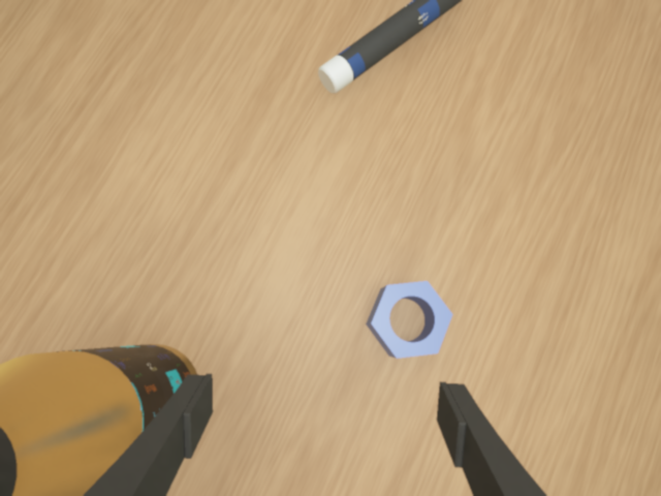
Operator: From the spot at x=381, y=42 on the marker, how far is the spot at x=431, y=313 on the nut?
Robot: Straight-line distance, the spot at x=381, y=42 on the marker to the spot at x=431, y=313 on the nut: 6.4 inches.
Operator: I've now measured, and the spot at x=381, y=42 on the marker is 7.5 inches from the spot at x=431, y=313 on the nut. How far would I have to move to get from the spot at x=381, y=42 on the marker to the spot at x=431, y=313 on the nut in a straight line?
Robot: Straight-line distance, the spot at x=381, y=42 on the marker to the spot at x=431, y=313 on the nut: 7.5 inches.
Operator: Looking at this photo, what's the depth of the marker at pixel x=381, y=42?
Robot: The marker at pixel x=381, y=42 has a depth from the camera of 13 inches.
